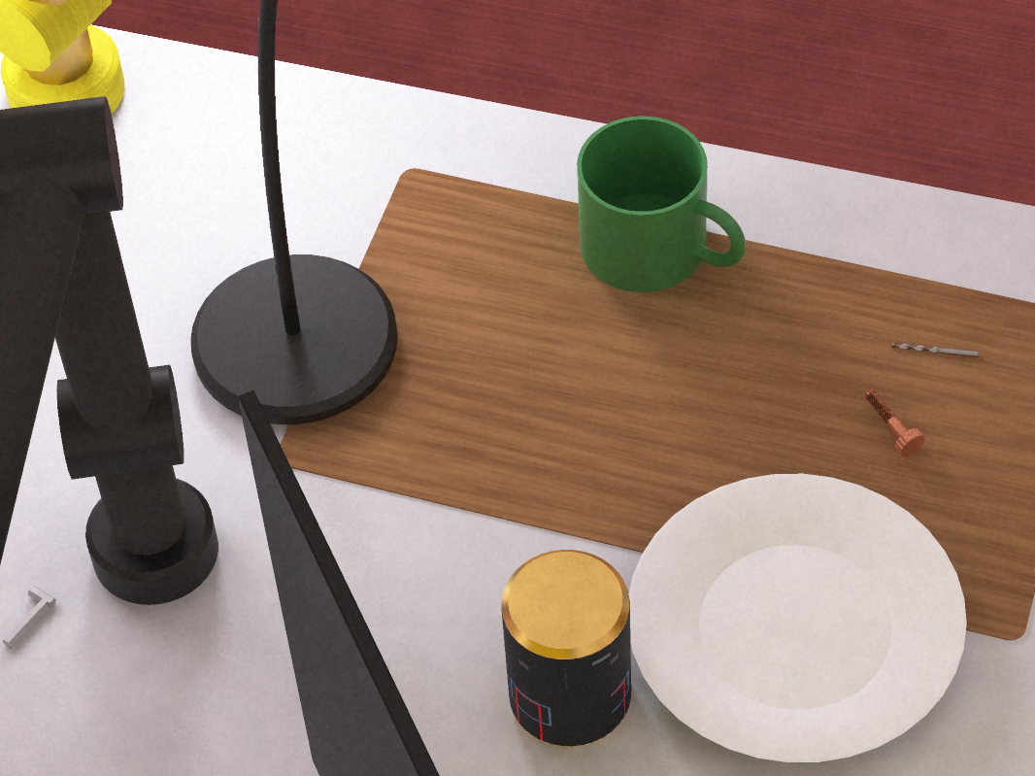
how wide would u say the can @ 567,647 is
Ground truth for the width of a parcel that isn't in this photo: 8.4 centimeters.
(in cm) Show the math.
Distance from the camera ≈ 162.0 cm
Edges: (505, 649), (630, 646)
Apparent size = √((630 - 505)² + (649 - 646)²) = 125 px
Focal length ≈ 2810 px
True size = distance from the camera · apparent size / focal length = 162.0 · 125 / 2810 = 7.2 cm
